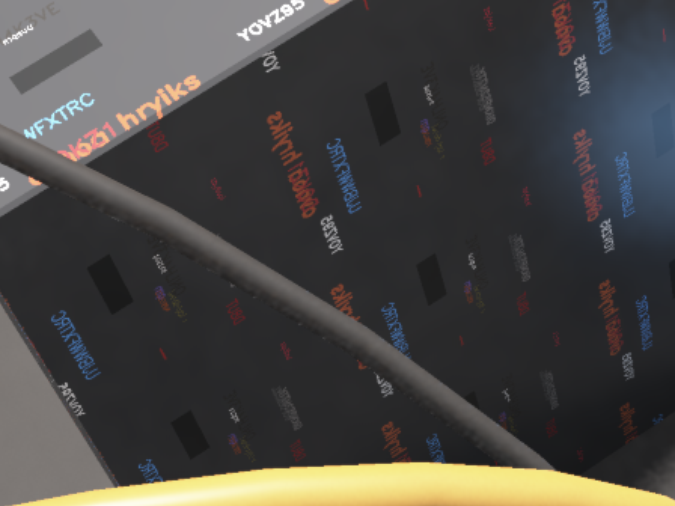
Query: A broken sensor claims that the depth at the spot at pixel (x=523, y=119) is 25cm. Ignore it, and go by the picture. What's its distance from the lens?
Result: Approximately 40cm
